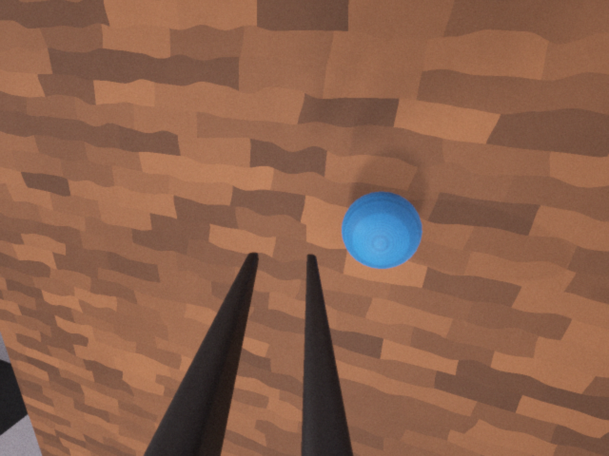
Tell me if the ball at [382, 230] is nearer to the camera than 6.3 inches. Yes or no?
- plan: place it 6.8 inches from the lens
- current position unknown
Yes.
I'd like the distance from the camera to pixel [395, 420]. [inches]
8.5
